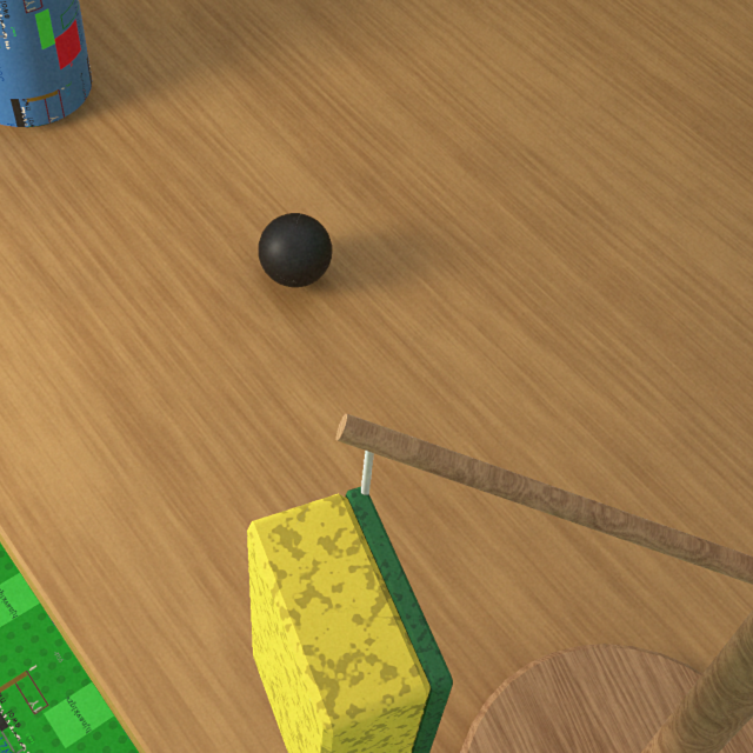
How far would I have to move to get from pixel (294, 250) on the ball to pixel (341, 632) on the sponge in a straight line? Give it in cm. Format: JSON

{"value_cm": 38.1}

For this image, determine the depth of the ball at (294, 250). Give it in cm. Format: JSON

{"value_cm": 66}

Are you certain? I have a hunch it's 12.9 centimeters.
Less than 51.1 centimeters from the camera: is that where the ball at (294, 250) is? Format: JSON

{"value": false}

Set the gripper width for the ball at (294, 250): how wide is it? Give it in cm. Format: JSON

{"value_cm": 4.1}

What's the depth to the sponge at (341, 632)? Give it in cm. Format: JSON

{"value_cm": 30.6}

